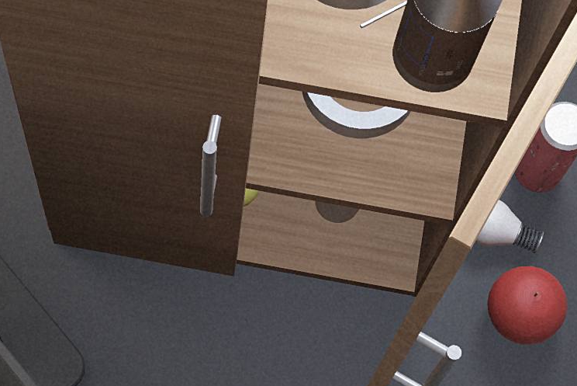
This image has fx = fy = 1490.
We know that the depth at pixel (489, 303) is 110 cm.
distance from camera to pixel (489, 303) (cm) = 110
